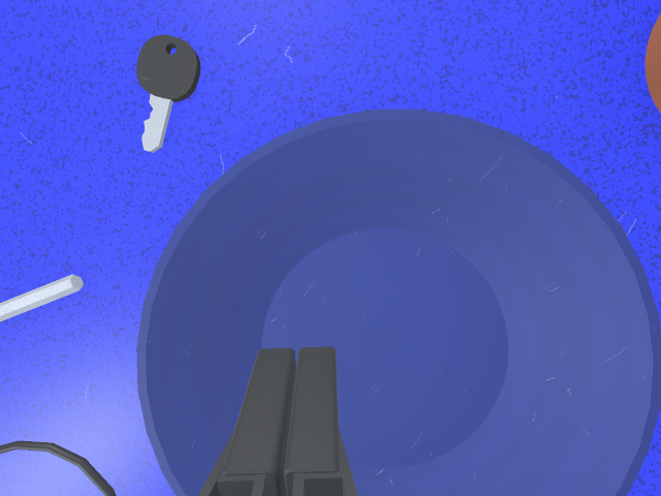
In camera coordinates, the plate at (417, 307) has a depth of 4.8 inches.
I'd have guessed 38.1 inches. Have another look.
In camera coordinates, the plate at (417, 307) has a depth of 4.8 inches.
